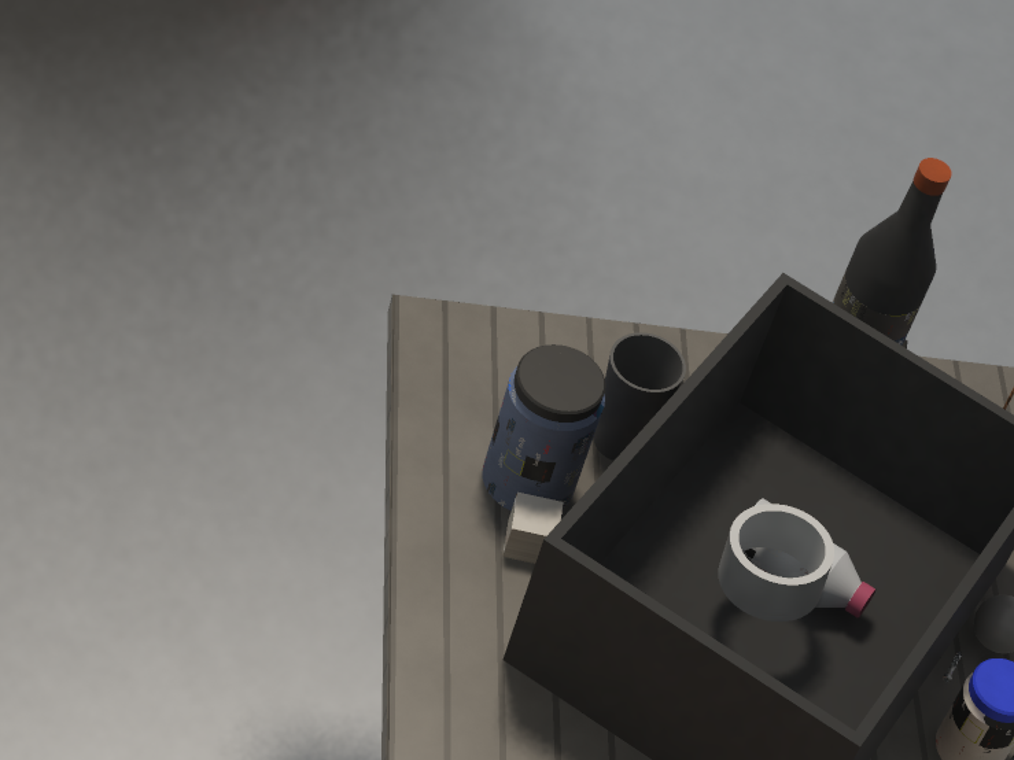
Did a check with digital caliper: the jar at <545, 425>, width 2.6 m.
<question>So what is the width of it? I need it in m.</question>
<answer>It looks closer to 0.08 m, so I'd double-check that 2.6 m.</answer>
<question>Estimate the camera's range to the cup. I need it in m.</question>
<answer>about 2.34 m</answer>
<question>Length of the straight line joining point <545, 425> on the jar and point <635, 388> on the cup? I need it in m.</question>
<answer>about 0.11 m</answer>
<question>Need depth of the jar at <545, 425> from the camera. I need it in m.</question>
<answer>about 2.27 m</answer>
